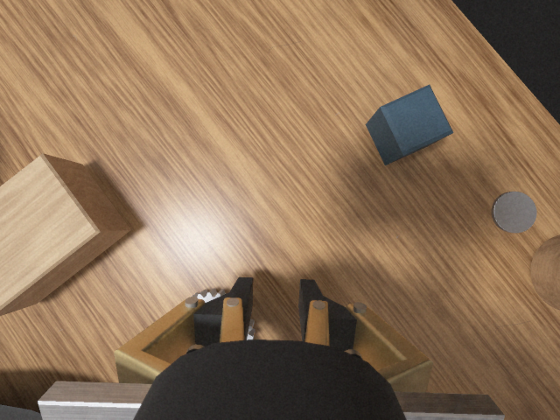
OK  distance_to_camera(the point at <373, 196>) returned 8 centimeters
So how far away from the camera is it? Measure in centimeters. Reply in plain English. In camera coordinates, the point at <373, 196> has a depth of 8 centimeters.
